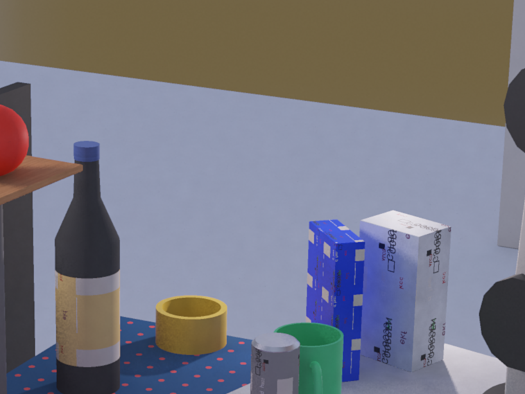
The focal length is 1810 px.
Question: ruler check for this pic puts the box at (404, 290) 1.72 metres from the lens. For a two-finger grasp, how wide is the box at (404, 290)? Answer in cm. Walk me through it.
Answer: Distance from the camera = 172.0 cm (given)
Opposite edges: (363, 288), (447, 293)
Apparent size = √((447 - 363)² + (293 - 288)²) = 84 px
True size = distance from the camera × apparent size / focal length = 172.0 × 84 / 1810 = 8.0 cm
